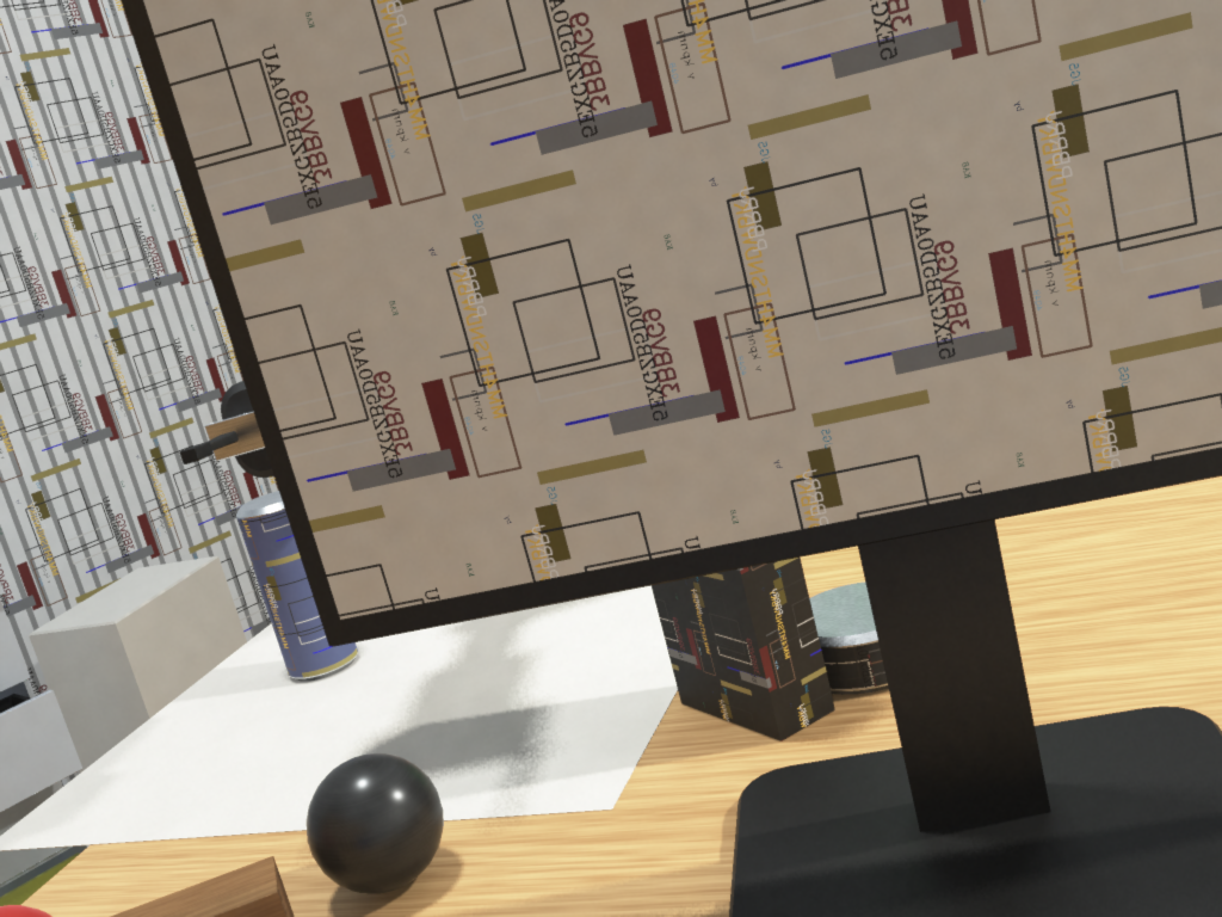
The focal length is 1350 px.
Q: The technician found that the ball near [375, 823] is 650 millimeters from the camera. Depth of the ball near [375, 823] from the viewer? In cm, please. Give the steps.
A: Depth ≈ 65.0 cm (as stated)
So the depth is 65.0 cm.
